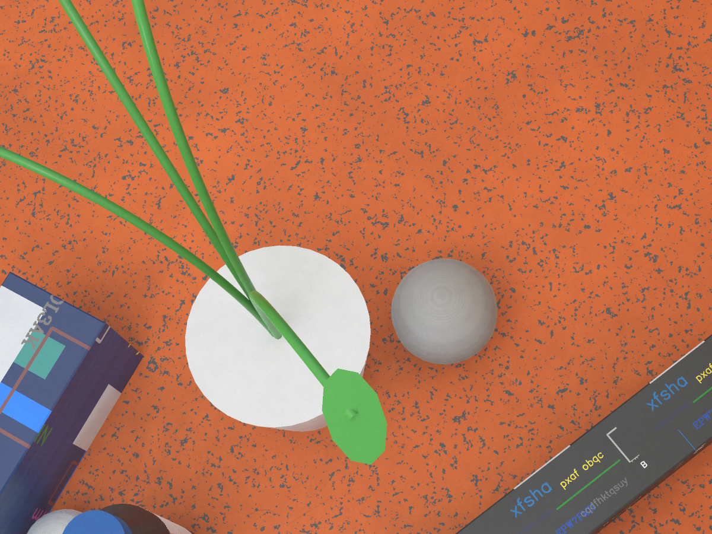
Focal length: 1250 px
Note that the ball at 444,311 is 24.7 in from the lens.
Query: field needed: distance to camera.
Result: I'll go with the given 24.7 in.
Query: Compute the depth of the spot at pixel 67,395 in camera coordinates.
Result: 24.8 in from the camera.
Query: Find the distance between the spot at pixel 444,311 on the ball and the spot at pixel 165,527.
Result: It comes to 6.7 in.
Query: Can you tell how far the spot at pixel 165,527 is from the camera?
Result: 23.1 in from the camera.
